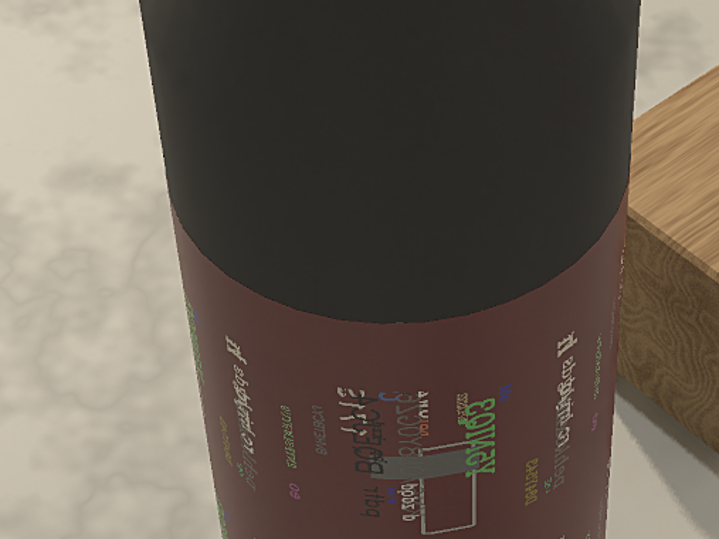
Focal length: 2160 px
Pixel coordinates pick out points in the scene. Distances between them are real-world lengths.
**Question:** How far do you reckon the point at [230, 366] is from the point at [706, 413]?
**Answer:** 16.8 cm

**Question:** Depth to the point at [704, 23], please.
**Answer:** 59.8 cm

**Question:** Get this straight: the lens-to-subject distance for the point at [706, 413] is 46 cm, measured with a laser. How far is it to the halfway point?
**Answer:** 23 cm

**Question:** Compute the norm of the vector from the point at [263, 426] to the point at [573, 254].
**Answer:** 5.9 cm

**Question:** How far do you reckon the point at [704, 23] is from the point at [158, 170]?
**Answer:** 14.8 cm

